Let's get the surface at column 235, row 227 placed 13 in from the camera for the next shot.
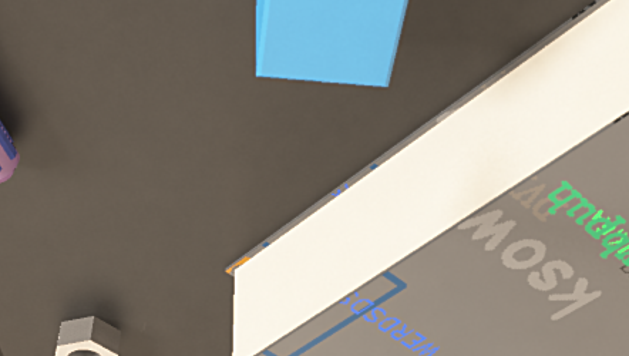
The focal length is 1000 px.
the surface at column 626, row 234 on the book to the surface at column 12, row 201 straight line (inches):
5.5
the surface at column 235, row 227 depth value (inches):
9.7
